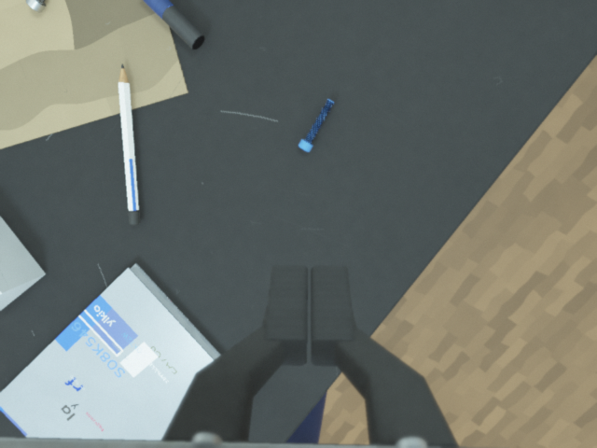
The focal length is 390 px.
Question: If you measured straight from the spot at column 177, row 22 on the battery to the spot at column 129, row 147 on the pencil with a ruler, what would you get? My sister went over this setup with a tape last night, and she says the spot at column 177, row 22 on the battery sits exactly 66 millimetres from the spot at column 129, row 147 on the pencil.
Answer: I get 66 millimetres.

